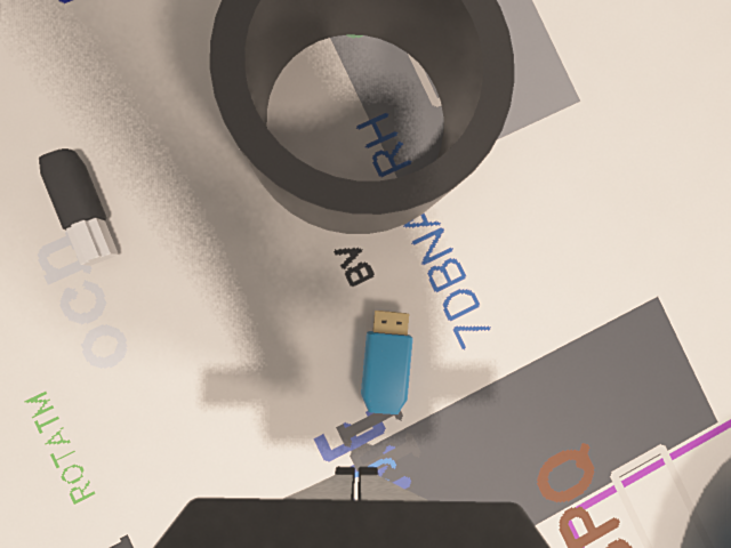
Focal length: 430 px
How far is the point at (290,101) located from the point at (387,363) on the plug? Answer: ~117 mm
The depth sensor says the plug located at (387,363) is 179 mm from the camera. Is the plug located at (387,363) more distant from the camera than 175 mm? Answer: Yep
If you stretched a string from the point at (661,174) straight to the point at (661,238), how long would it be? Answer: ~30 mm
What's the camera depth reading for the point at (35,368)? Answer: ~177 mm
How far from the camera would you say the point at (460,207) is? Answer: ~195 mm
